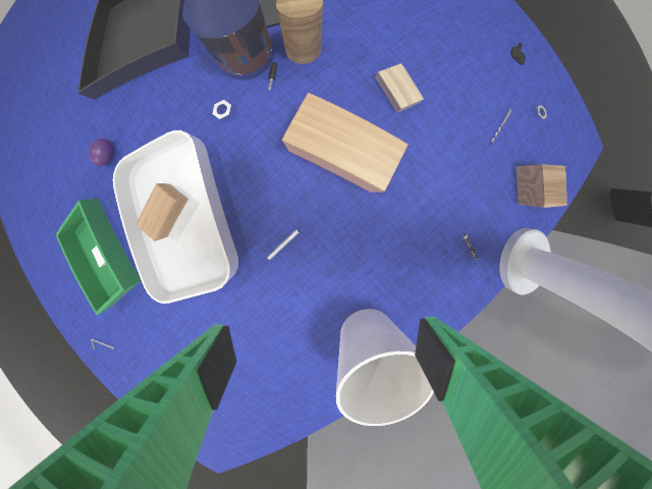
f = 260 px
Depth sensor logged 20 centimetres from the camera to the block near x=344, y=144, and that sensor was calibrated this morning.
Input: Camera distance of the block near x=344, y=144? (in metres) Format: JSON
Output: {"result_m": 0.2}
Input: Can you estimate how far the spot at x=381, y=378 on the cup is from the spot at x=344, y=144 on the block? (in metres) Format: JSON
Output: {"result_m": 0.236}
